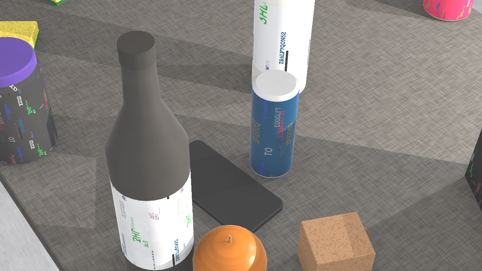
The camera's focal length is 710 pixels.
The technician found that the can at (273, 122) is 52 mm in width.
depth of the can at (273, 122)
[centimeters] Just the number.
79.6
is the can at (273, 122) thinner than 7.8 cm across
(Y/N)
Y
